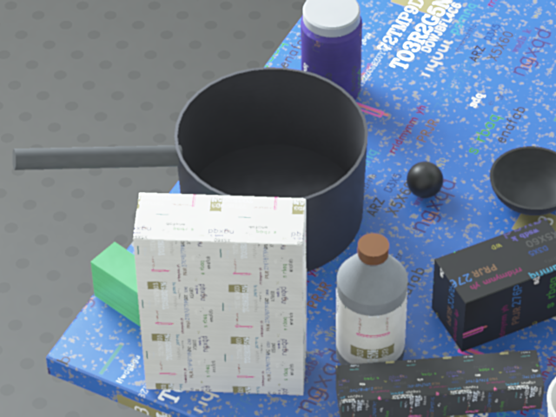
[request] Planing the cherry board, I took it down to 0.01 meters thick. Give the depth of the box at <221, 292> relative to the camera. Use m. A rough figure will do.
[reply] 2.1
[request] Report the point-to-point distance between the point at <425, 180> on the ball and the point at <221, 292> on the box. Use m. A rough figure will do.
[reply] 0.4
